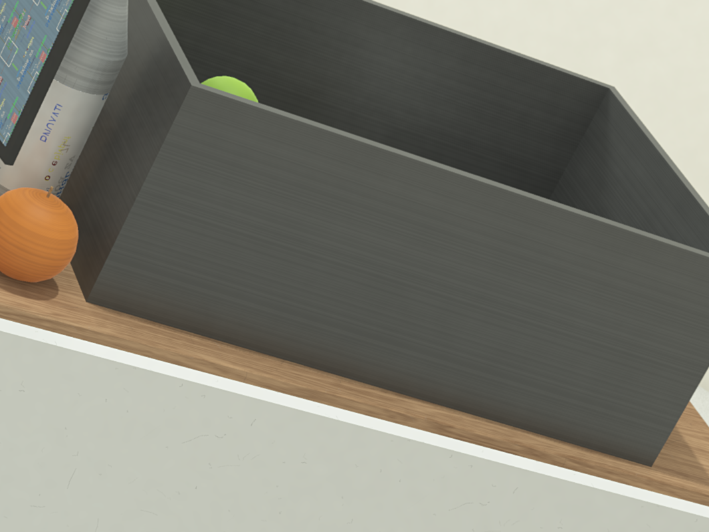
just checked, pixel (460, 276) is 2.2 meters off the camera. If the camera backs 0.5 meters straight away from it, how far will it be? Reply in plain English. Going by the figure you gave, it's 2.7 meters.
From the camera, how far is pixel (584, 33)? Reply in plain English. Depth: 4.7 meters.
